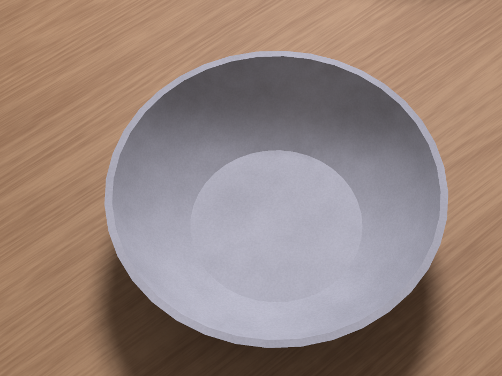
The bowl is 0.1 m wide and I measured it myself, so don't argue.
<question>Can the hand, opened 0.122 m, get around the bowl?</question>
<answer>yes</answer>
